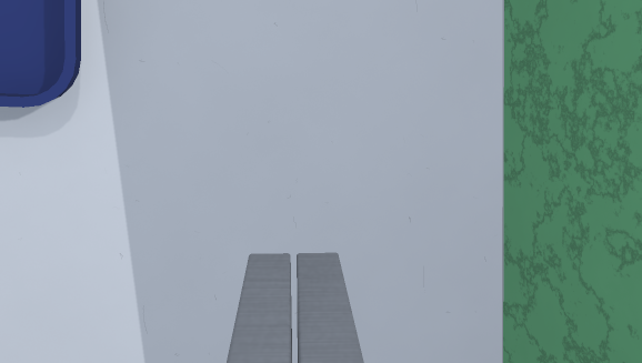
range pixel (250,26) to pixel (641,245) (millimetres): 382
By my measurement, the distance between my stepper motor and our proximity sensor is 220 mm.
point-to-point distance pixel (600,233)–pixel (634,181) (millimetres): 68
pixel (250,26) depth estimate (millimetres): 313
